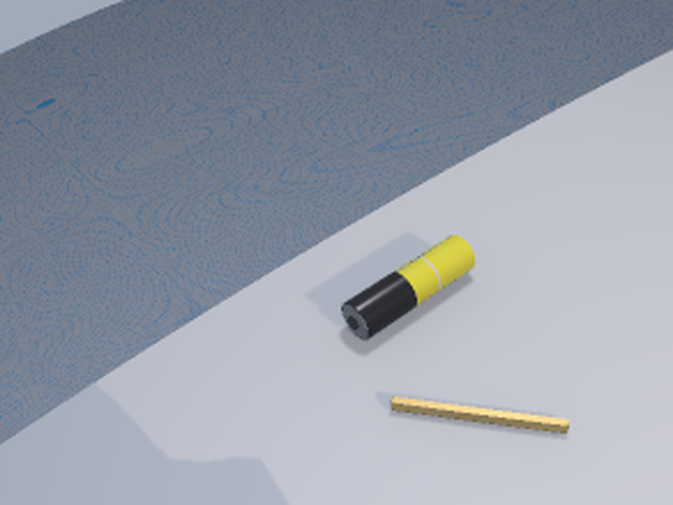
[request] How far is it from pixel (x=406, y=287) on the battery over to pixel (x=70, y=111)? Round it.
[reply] 280 cm
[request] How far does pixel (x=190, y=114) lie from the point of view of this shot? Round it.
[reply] 237 cm
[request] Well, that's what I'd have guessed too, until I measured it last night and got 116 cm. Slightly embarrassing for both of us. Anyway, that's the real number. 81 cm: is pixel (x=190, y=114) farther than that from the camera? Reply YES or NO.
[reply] YES
